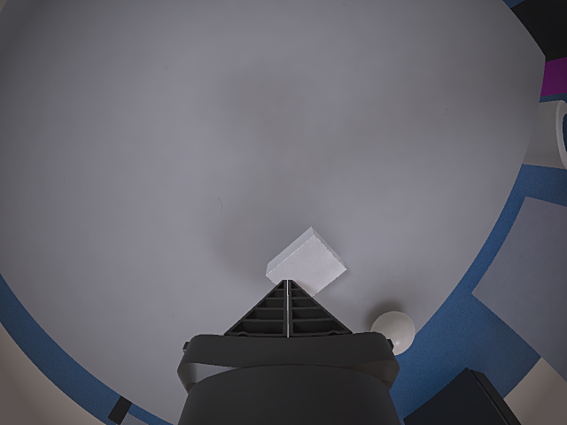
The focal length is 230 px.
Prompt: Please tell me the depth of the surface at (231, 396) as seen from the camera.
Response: 0.041m

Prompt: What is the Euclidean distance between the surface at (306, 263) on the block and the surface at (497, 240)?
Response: 1.561m

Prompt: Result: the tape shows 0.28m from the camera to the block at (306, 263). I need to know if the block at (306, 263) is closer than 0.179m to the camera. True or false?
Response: false

